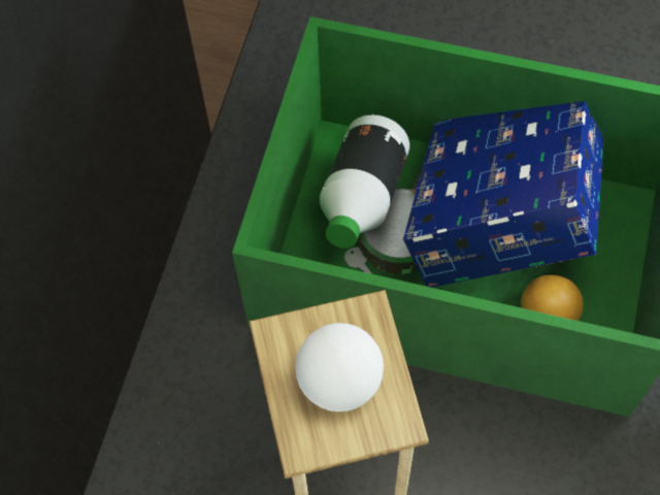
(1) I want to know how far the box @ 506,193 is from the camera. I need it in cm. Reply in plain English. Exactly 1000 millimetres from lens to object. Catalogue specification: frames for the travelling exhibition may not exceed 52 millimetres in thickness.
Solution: Measured from the camera, the box @ 506,193 is 100 centimetres away.
